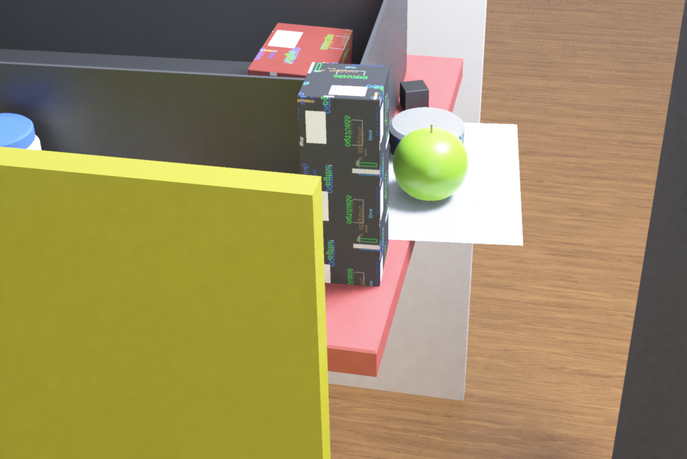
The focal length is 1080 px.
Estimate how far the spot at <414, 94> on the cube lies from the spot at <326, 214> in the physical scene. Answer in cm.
36.5
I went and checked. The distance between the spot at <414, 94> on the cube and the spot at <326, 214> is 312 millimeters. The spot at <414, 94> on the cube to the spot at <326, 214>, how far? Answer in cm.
31.2
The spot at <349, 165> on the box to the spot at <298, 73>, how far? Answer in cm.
24.5
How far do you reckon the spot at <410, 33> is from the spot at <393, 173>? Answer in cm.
43.6
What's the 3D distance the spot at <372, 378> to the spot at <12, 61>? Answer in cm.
77.6
